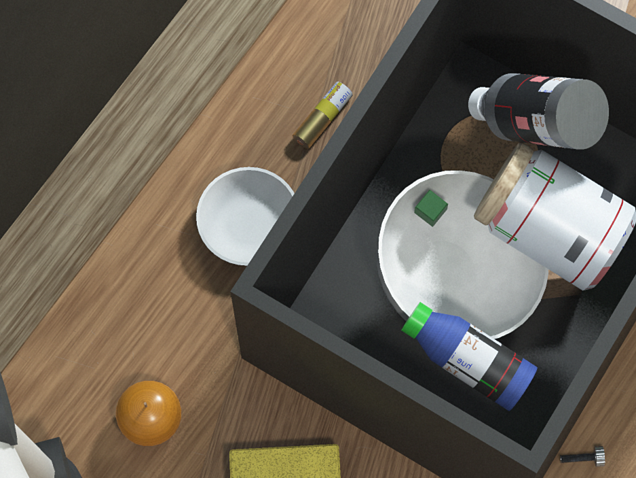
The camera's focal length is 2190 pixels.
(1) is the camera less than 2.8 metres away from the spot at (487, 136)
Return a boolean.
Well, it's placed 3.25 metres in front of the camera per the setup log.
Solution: False
